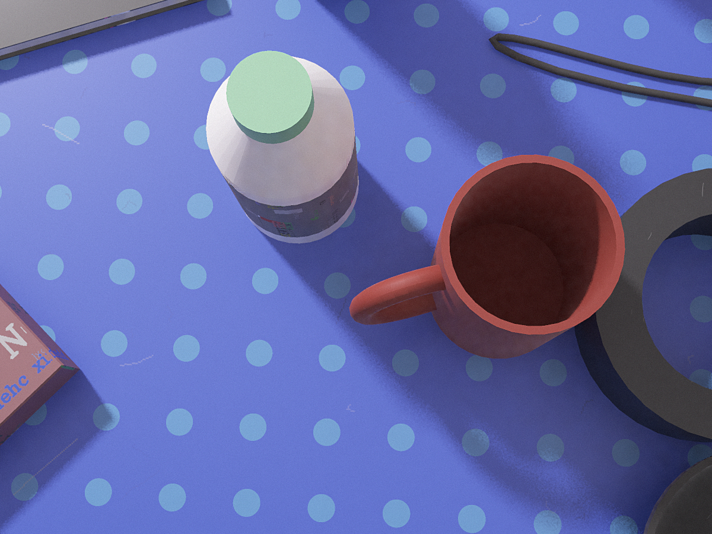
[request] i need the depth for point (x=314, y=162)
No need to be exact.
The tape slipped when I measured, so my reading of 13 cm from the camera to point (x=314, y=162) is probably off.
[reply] About 38 cm.
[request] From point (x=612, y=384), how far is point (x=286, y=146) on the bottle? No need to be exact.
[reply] Straight line: 18 cm.
